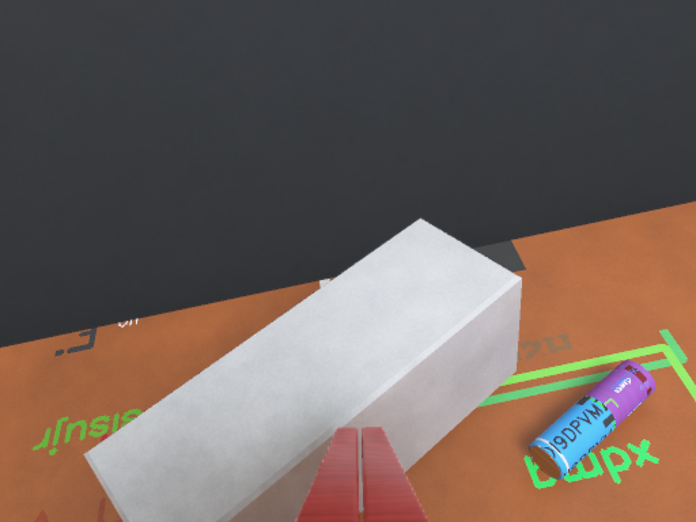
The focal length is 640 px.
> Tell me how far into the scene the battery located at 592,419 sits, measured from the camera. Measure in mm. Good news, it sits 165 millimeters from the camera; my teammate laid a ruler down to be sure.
165 millimeters
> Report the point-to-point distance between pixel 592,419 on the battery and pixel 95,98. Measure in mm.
398 millimeters
